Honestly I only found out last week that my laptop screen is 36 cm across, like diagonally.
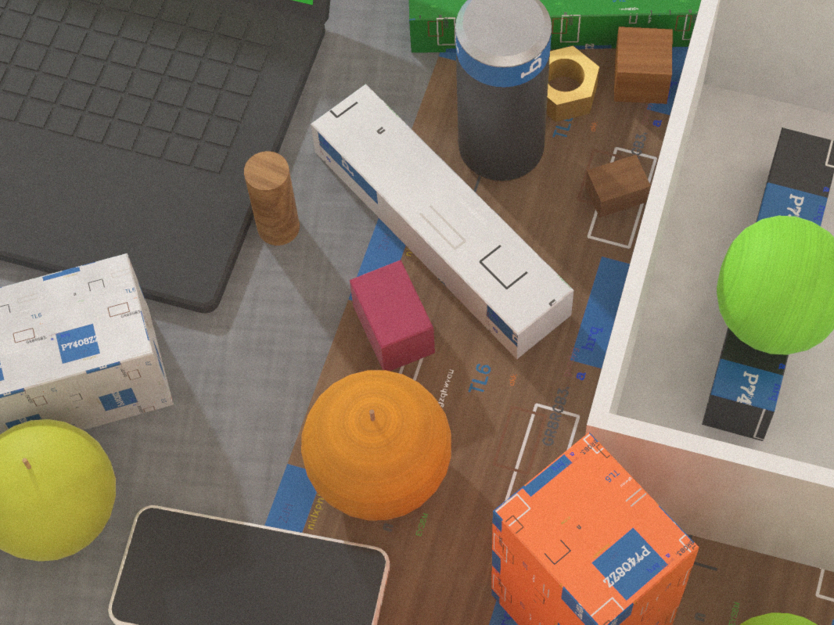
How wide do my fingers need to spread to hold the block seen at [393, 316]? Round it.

4 cm.

